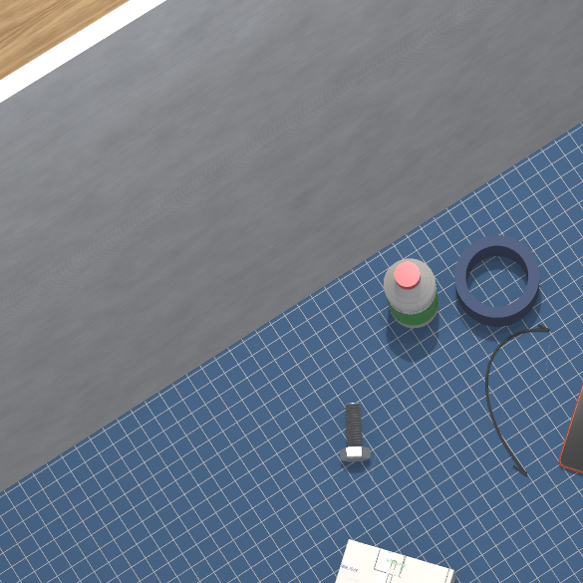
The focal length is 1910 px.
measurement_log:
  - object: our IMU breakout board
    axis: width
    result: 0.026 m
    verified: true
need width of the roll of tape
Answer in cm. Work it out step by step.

Depth ~ 231.1 cm
Opposite edges: (454, 281), (538, 281)
Size in the image = 538 - 454 = 84 px
Physical size = depth * size in the image / focal length = 231.1 * 84 / 1910 = 10.2 cm
